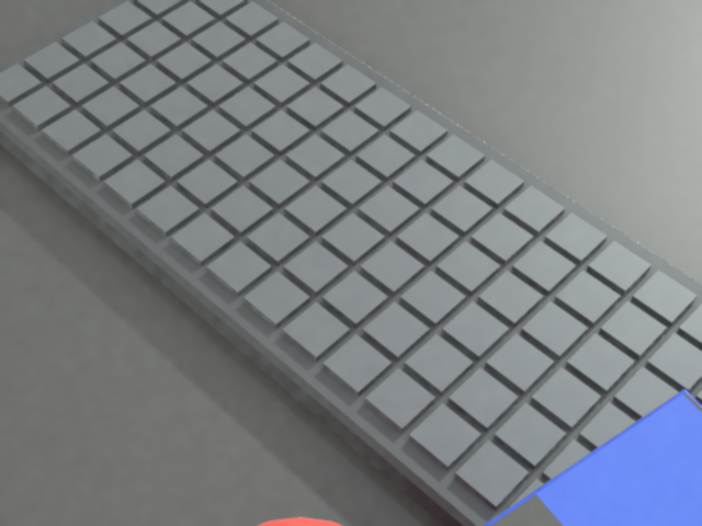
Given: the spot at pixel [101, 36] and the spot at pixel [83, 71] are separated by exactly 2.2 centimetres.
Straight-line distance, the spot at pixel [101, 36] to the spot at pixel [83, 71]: 2.2 centimetres.
